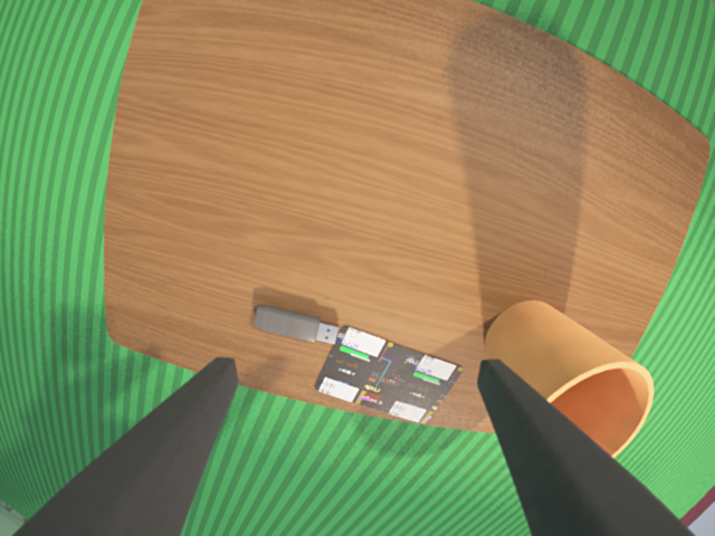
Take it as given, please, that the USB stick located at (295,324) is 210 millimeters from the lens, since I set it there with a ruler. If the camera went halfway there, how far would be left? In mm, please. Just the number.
105
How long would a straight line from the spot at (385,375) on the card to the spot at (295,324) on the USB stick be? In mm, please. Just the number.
68
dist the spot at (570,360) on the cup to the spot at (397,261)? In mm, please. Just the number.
105
